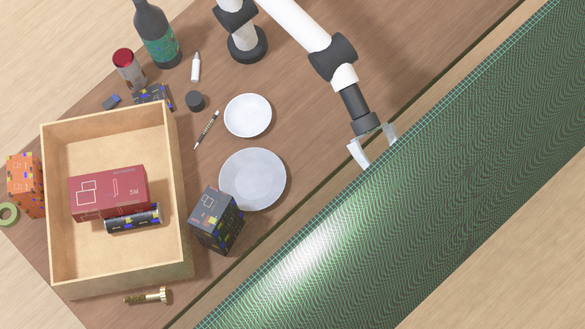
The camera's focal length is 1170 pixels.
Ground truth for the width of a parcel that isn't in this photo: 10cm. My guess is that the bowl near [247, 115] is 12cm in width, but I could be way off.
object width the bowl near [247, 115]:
11cm.
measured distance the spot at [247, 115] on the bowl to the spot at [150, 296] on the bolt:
50cm.
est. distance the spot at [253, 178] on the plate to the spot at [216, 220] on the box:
23cm.
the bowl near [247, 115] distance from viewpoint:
280cm.
